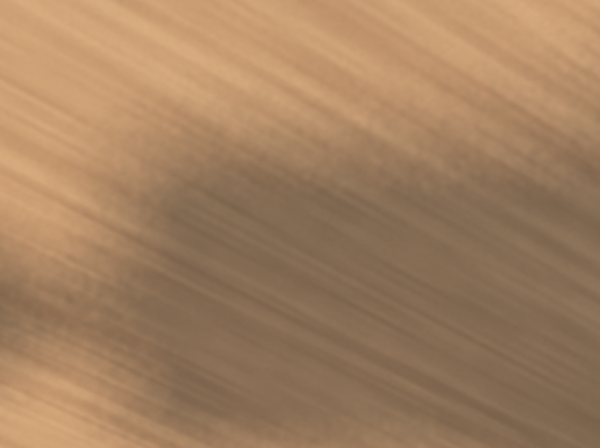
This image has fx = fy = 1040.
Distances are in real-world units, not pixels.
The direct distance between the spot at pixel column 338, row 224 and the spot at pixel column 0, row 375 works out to 57 millimeters.
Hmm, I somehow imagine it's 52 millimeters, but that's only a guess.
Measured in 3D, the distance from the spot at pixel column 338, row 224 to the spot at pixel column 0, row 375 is 57 millimeters.
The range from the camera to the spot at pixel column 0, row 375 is 157 millimeters.
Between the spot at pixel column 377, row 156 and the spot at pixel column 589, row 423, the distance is 61 millimeters.
